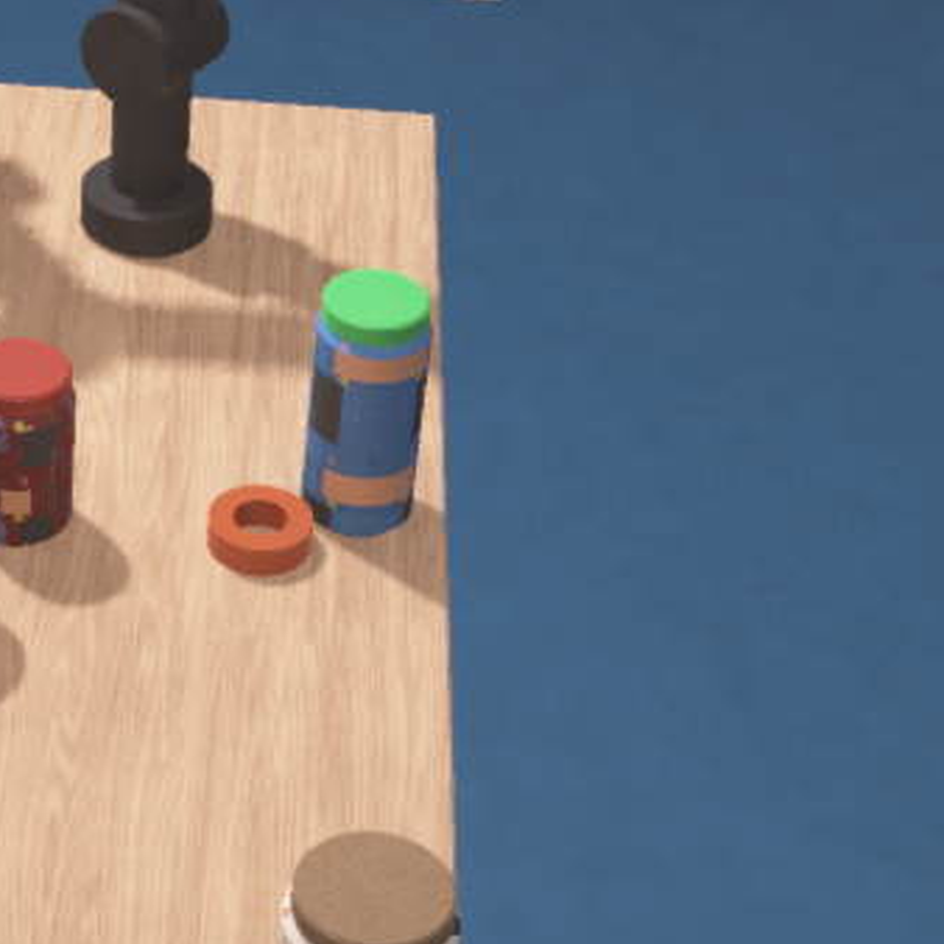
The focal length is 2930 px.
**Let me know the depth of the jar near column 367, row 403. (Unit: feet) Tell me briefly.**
The camera sees the jar near column 367, row 403 at a depth of 5.3 ft.

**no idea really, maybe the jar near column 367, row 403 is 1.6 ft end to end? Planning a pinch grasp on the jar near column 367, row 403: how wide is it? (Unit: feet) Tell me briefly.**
The physical width of the jar near column 367, row 403 comes out to 0.2 ft.

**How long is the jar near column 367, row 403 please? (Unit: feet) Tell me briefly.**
The longest visible dimension of the jar near column 367, row 403 is 0.5 ft.

